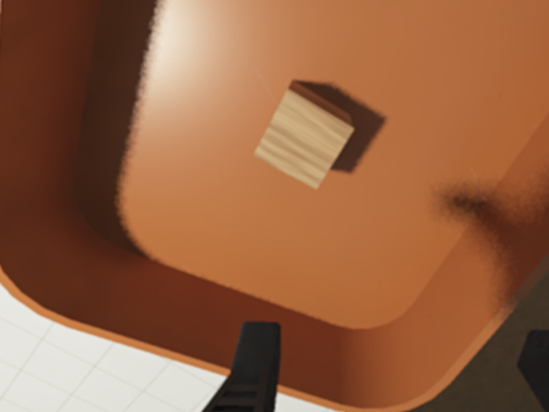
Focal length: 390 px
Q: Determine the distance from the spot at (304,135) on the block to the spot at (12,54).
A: 118 millimeters
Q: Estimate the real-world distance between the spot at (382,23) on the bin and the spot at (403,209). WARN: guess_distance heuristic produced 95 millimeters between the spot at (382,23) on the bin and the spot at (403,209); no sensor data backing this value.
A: 104 millimeters
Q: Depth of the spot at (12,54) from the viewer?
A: 163 millimeters
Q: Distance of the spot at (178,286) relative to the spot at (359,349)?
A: 129 millimeters
